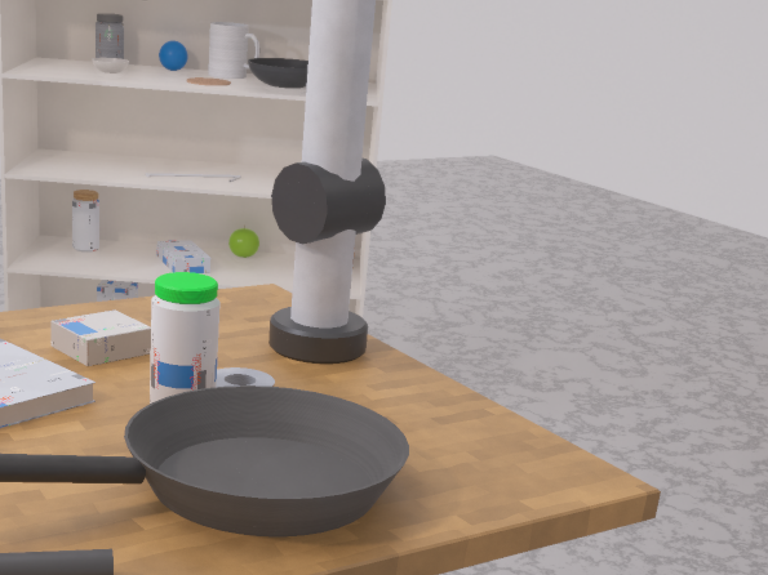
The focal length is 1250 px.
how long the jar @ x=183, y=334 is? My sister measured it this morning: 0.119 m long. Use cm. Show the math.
Real size ≈ 11.9 cm (from the question)
So the length is 11.9 cm.
